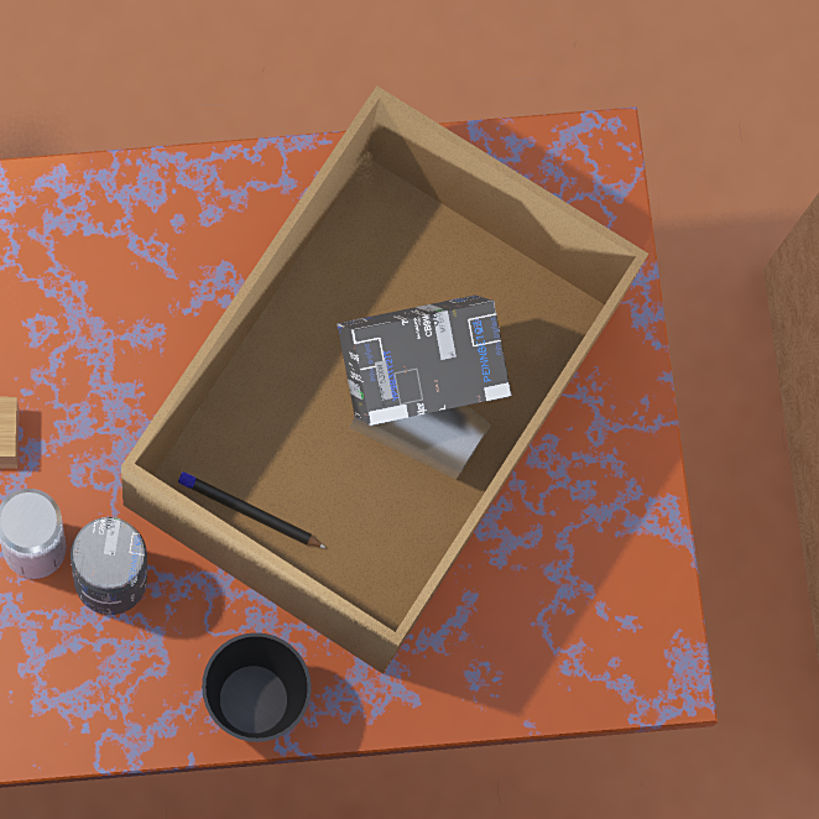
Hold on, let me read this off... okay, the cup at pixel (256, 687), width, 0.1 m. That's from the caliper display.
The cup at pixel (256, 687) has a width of 0.1 m.
